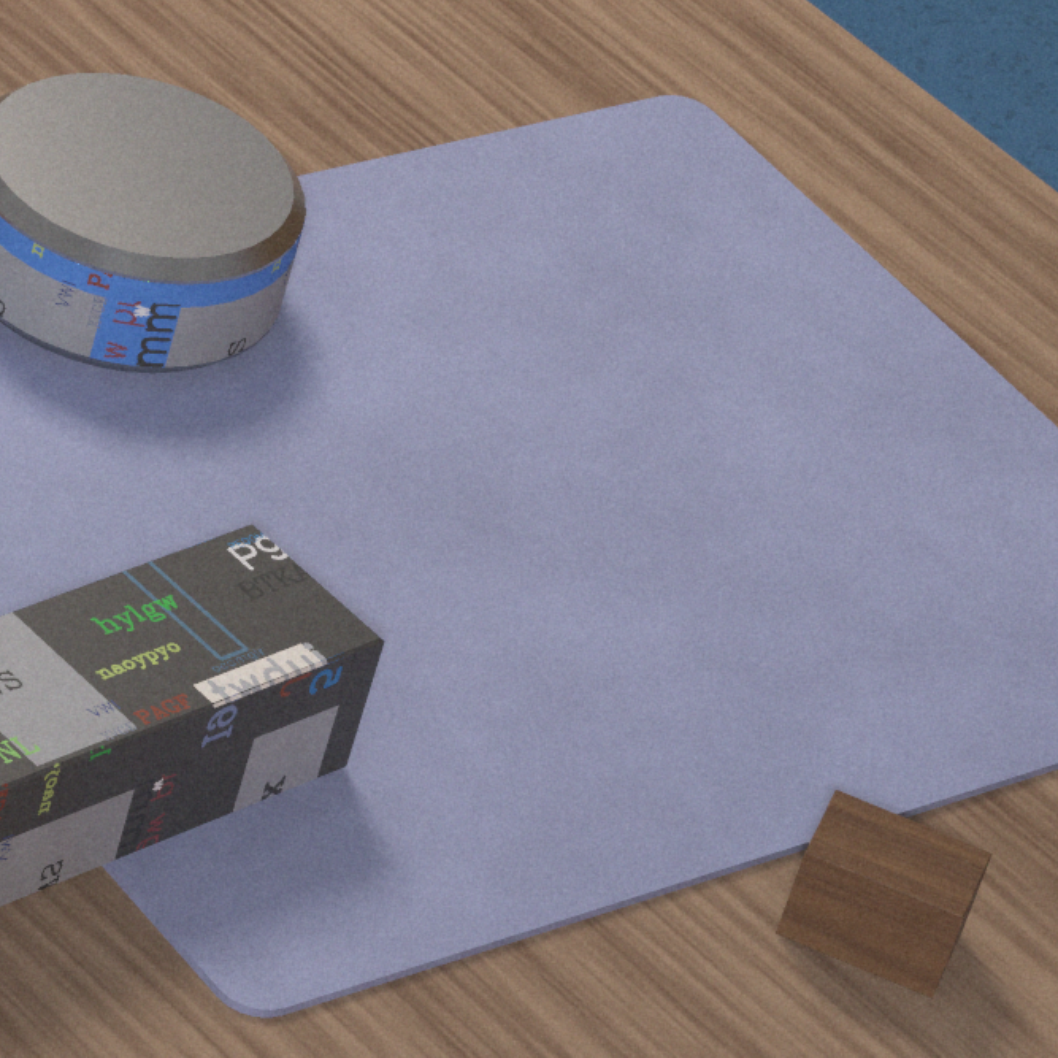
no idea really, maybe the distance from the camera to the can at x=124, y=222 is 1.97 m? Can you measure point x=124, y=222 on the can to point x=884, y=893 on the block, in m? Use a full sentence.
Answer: As the crow flies, point x=124, y=222 on the can to point x=884, y=893 on the block is 0.26 m.
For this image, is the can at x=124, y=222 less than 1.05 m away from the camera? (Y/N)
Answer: N
